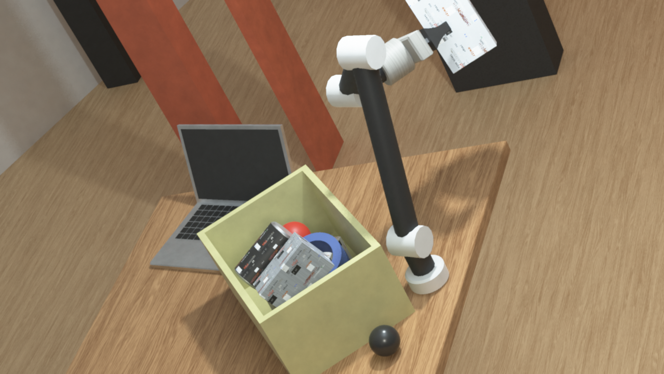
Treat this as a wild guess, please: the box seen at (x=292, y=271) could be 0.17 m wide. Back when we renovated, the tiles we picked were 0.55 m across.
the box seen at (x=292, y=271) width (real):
0.08 m
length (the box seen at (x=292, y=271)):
0.13 m
